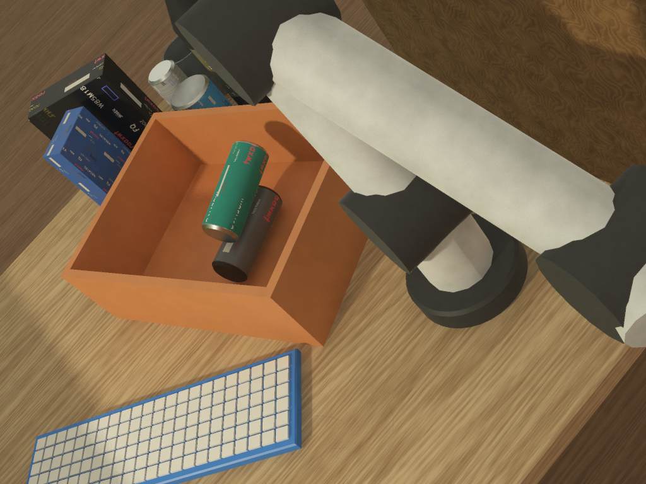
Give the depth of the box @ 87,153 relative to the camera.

134.4 centimeters.

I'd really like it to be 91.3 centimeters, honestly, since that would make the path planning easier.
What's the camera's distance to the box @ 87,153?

134.4 centimeters.

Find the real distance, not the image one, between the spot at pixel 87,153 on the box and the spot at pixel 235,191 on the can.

32.7 centimeters.

